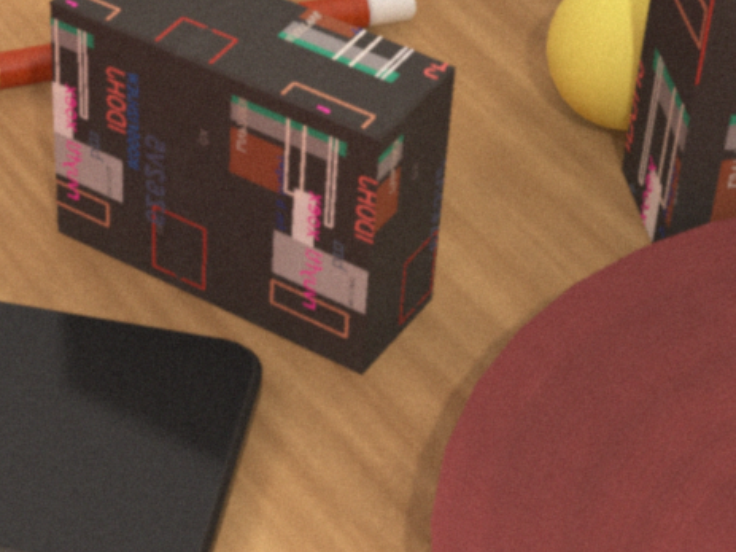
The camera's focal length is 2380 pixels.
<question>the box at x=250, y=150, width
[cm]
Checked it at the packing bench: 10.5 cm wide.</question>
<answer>10.5 cm</answer>
